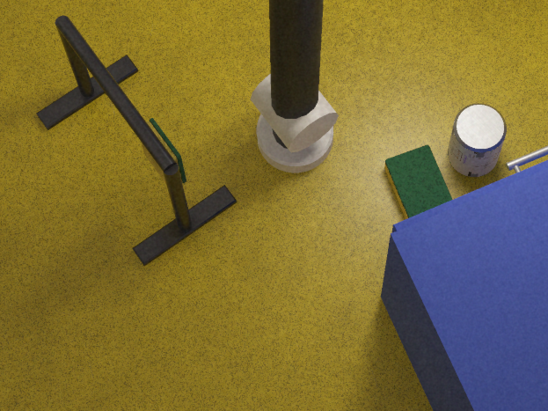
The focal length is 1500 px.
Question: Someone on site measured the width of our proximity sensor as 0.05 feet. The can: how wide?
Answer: Approximately 0.2 feet

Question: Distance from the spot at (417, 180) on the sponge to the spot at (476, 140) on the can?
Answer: Approximately 0.4 feet

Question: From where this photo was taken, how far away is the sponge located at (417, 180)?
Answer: Approximately 7 feet

